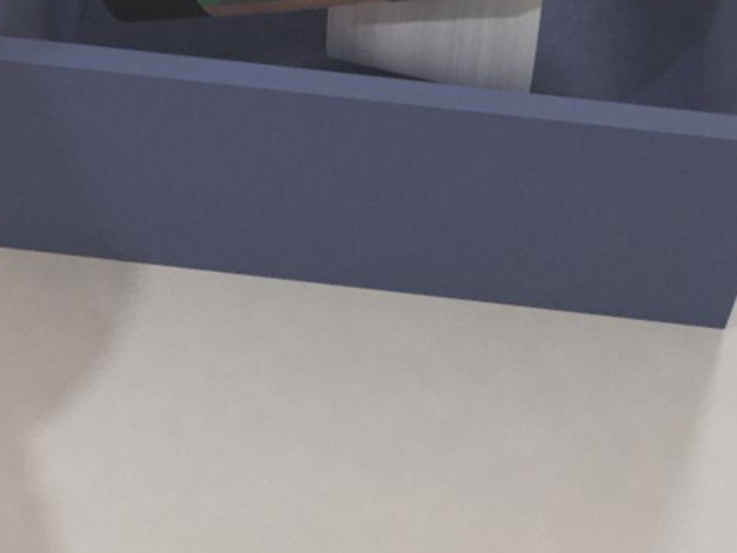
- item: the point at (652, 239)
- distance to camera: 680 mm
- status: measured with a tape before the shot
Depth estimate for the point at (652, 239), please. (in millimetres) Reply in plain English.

The depth is 680 mm.

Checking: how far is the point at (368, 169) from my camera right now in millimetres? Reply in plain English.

The depth is 664 mm.

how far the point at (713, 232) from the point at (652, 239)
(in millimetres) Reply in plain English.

23 mm

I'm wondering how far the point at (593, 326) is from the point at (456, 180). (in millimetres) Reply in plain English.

It comes to 101 mm.

